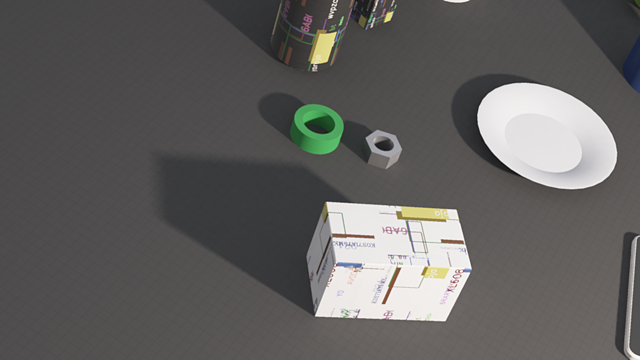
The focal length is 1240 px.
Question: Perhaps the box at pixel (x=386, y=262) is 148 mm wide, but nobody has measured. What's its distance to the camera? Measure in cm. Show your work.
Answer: Actual span ≈ 9.8 cm
Edges: (386, 318), (391, 206)
Apparent span = √((391 − 386)² + (318 − 206)²) = 112 px
Distance from the camera = focal length × actual span / apparent span = 1240 × 9.8 / 112 = 108.5 cm
